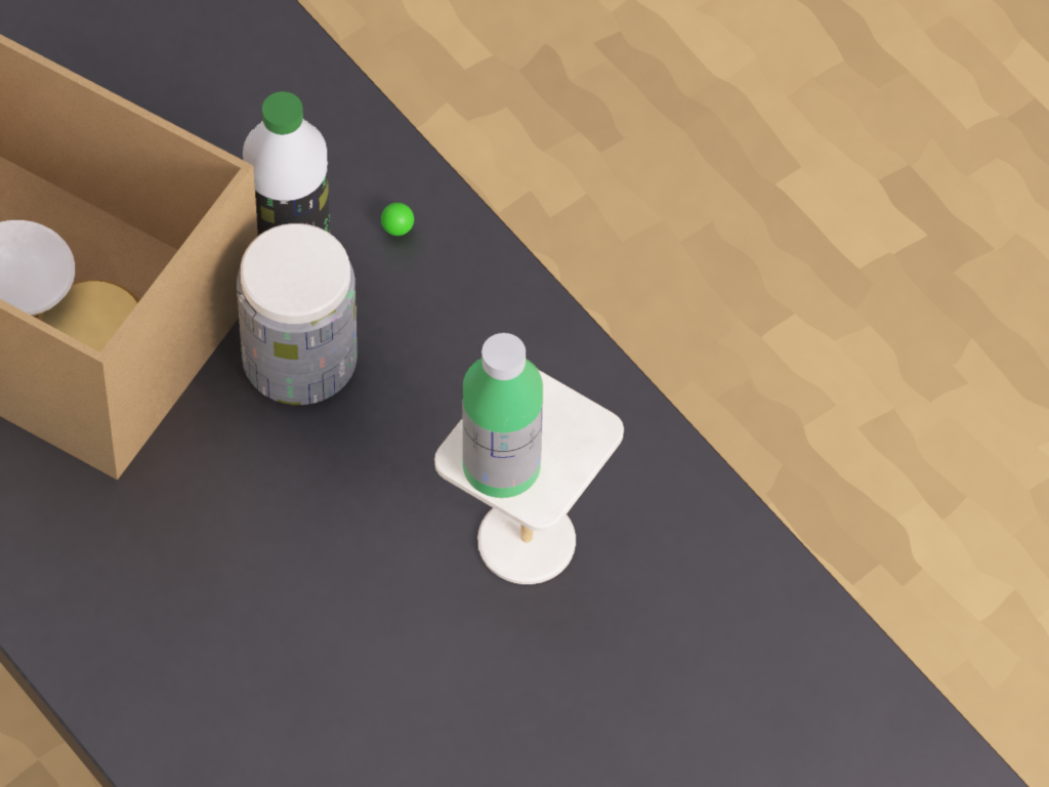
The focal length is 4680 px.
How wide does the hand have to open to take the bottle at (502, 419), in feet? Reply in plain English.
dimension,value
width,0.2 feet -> 0.2 feet
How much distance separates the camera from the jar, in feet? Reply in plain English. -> Depth: 12.5 feet.
